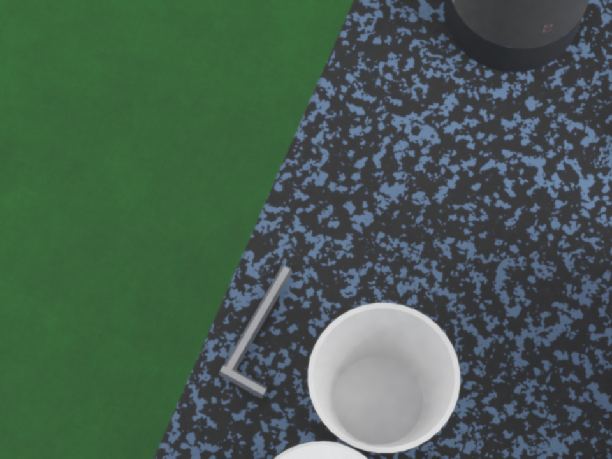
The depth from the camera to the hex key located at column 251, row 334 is 1030 mm.
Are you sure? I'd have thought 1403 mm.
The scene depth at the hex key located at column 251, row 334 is 1030 mm.
